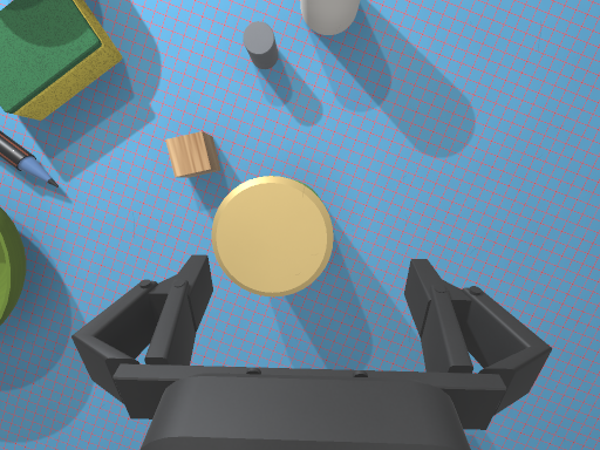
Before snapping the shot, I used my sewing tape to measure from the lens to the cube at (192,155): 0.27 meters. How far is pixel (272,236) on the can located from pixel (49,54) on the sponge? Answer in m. roughly 0.232 meters
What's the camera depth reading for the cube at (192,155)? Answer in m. 0.27 meters
